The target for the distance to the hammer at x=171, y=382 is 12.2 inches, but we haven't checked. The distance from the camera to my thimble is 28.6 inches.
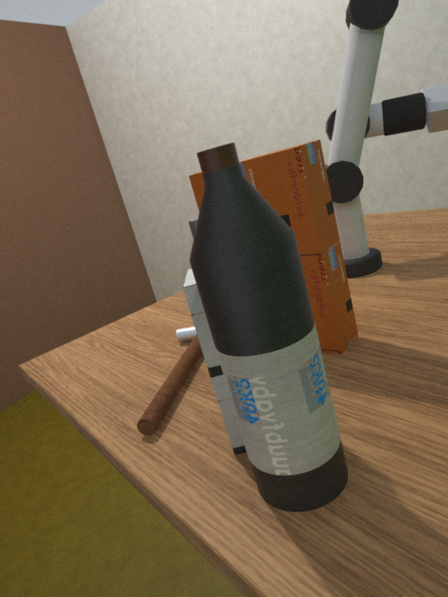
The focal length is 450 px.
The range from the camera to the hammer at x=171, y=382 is 25.3 inches.
